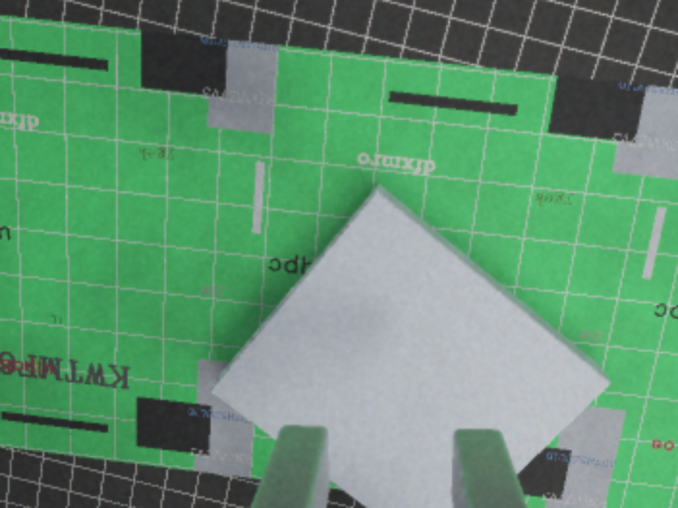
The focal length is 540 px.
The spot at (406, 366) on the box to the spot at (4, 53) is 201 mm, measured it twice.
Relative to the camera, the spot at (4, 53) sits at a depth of 221 mm.
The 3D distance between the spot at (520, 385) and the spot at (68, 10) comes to 229 mm.
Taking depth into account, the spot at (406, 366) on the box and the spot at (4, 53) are 201 mm apart.
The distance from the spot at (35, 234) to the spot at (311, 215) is 118 mm.
